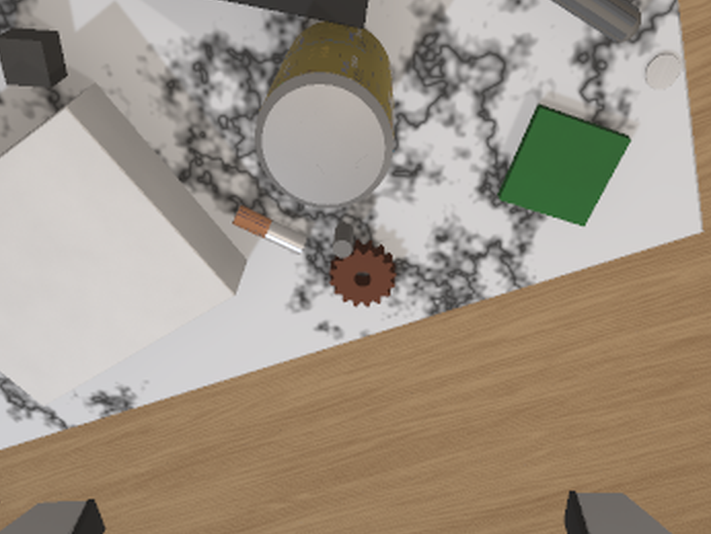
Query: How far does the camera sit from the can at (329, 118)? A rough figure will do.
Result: 33 centimetres
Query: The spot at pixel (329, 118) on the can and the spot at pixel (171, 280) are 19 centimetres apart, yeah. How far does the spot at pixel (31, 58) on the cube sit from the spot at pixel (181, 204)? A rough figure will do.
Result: 11 centimetres
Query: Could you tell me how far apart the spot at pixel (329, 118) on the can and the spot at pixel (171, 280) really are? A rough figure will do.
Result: 19 centimetres
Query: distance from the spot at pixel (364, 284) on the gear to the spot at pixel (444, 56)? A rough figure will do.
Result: 16 centimetres
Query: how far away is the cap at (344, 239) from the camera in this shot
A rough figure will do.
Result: 47 centimetres
